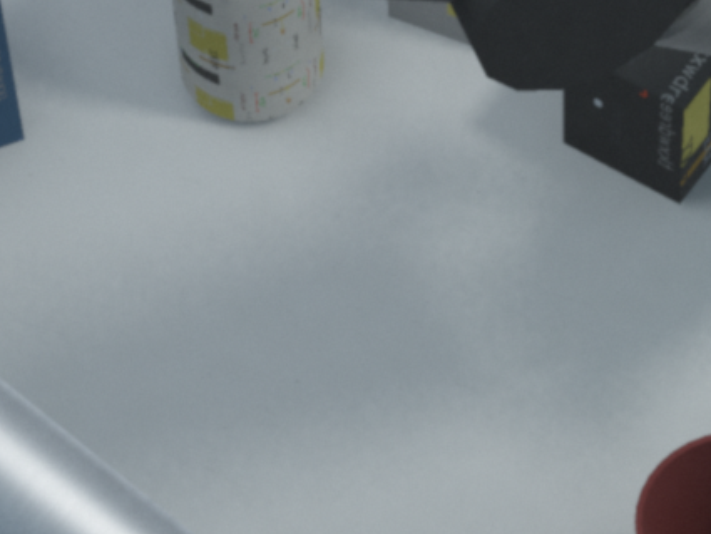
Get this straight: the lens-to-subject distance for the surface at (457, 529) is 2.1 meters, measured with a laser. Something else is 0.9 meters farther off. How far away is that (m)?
Going by the figure you gave, it's 3 meters.
